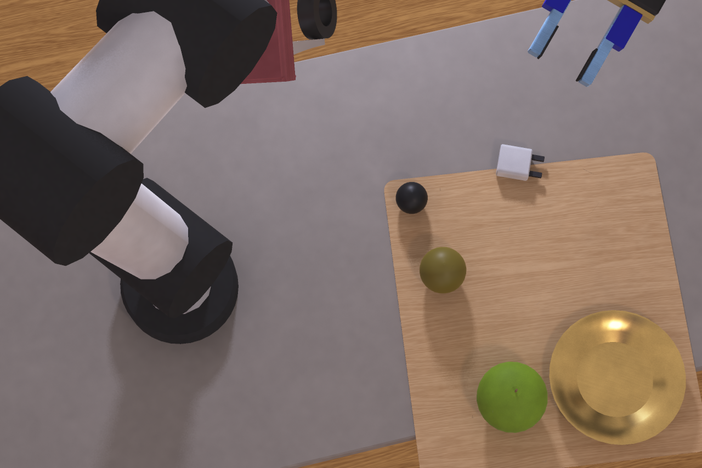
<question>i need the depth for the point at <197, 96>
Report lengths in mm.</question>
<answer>1149</answer>
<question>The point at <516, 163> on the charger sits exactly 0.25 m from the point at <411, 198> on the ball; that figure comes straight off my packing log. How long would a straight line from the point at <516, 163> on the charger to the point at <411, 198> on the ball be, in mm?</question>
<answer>250</answer>
